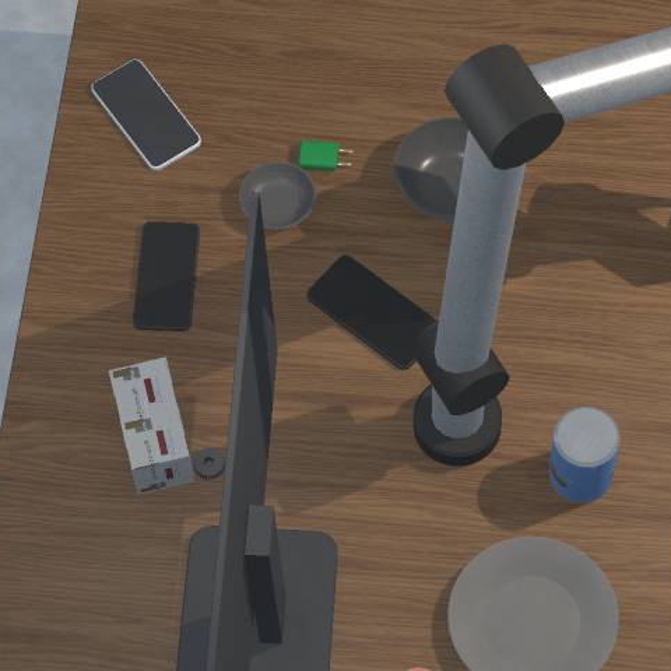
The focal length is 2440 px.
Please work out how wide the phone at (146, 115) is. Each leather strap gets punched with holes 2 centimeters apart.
7 centimeters
